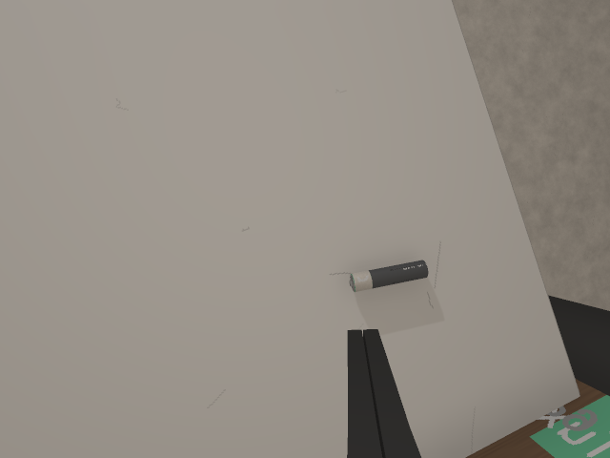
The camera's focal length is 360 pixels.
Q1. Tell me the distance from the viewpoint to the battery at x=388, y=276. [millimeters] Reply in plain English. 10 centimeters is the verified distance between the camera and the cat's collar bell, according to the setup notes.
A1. The camera is separated from the battery at x=388, y=276 by 198mm.

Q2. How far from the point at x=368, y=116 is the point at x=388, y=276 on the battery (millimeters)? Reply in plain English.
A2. Going straight from the point at x=388, y=276 on the battery to the point at x=368, y=116 covers 92mm.

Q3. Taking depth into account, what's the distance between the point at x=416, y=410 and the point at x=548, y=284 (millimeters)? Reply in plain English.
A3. From the point at x=416, y=410 to the point at x=548, y=284 it is 1279mm.

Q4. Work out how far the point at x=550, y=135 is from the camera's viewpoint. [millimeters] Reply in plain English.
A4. In camera coordinates, the point at x=550, y=135 has a depth of 1197mm.

